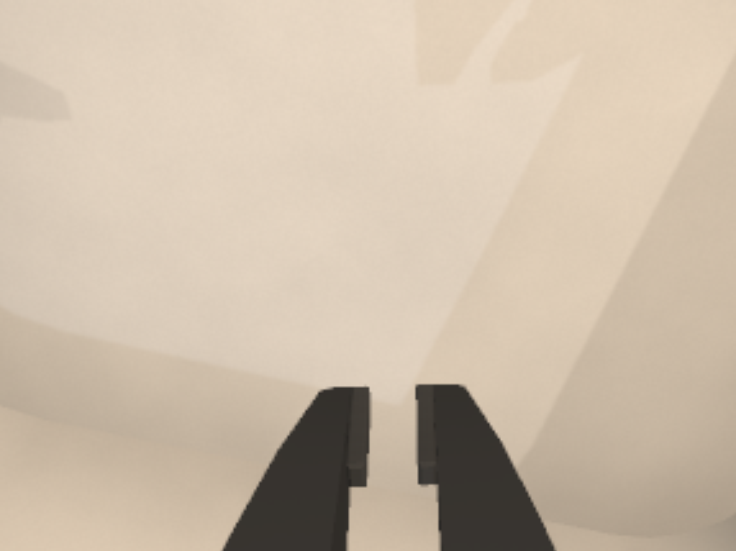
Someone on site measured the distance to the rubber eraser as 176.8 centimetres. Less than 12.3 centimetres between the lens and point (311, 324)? Nope.
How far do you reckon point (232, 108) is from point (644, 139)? Approximately 7.7 centimetres.
